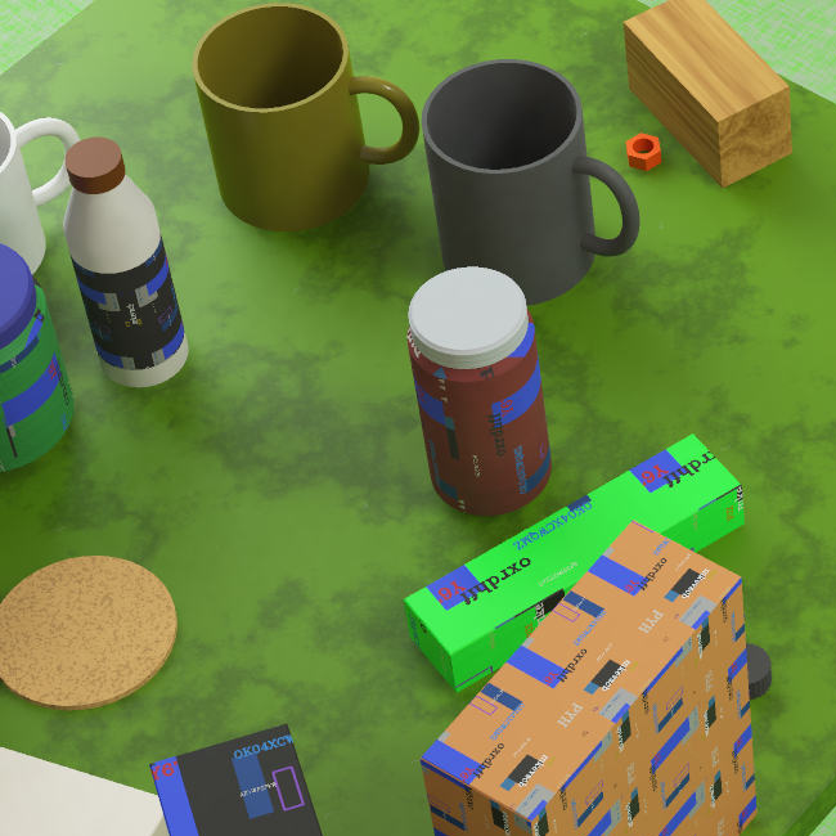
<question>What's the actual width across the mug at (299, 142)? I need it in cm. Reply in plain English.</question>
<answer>13 cm wide.</answer>
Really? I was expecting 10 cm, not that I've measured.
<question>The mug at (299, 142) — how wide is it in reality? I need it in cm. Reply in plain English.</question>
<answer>Around 13 cm, I'd say.</answer>
